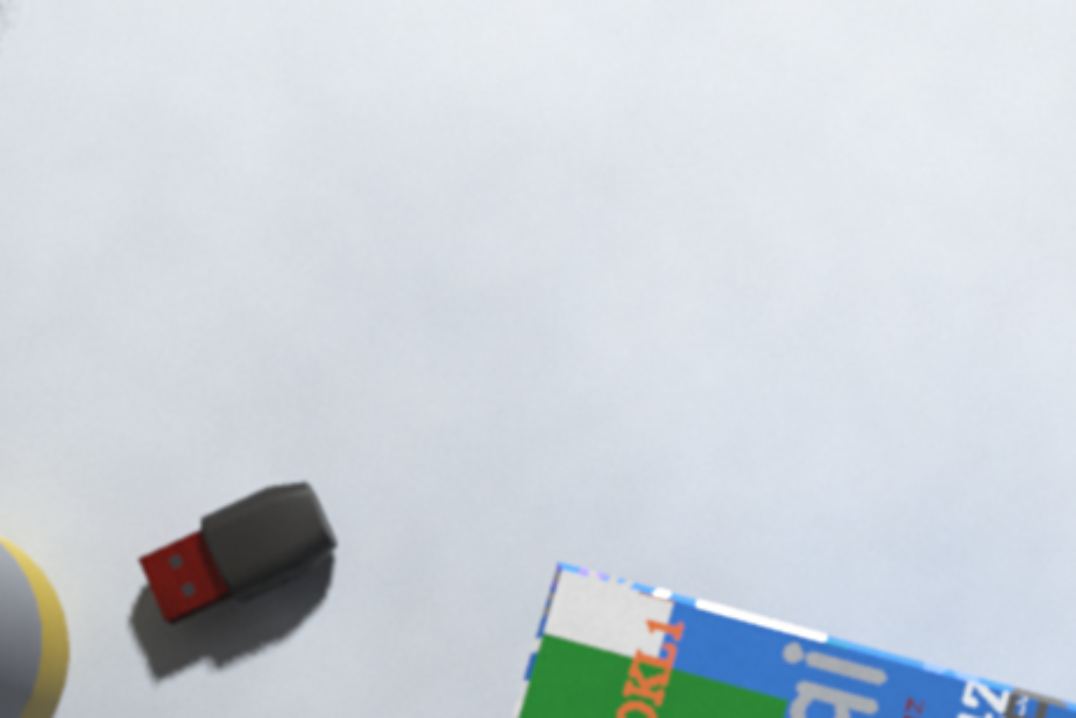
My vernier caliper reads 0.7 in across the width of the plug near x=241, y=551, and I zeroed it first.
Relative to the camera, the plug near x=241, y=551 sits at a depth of 21.7 in.
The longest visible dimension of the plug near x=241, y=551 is 1.4 in.
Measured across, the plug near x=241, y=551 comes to 0.7 in.
